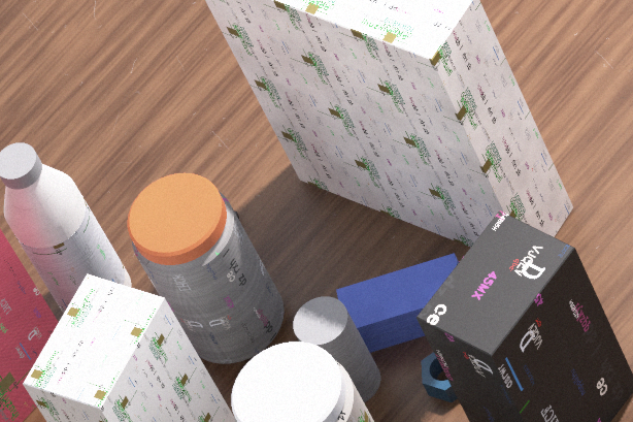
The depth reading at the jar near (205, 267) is 3.55 m.
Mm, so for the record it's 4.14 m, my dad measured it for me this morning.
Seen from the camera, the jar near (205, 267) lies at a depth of 4.14 m.
